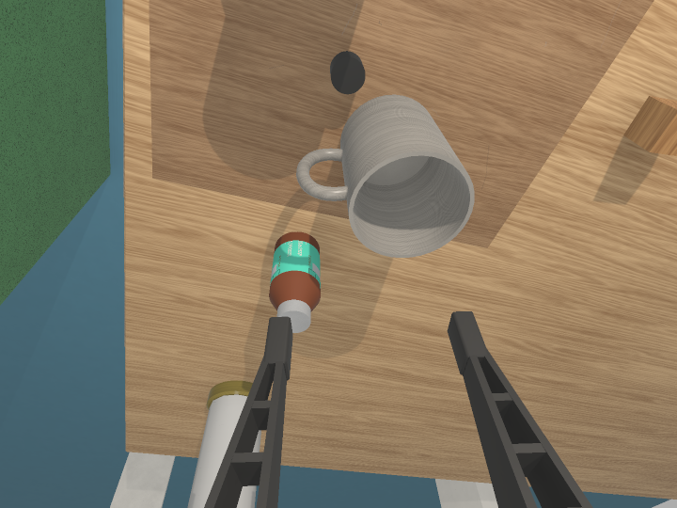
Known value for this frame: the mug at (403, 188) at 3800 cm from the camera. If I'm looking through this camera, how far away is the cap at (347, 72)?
28.5 cm
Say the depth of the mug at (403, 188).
It looks closer to 35.5 cm, so I'd double-check that 3800 cm.
